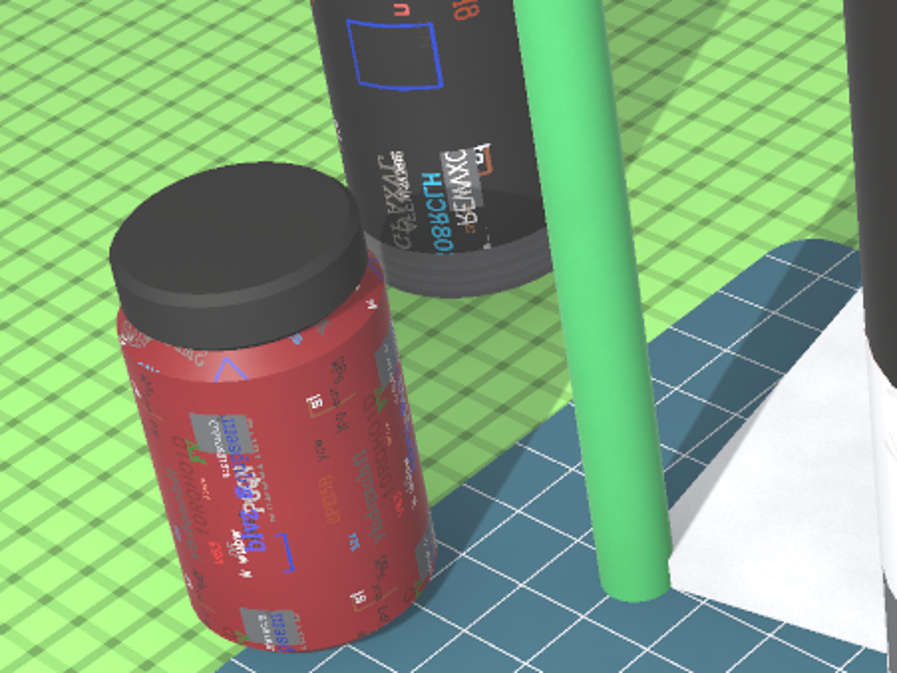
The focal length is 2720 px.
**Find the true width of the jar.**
about 6 centimeters

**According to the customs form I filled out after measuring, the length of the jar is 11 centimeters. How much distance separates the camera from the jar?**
about 57 centimeters

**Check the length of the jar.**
11 centimeters

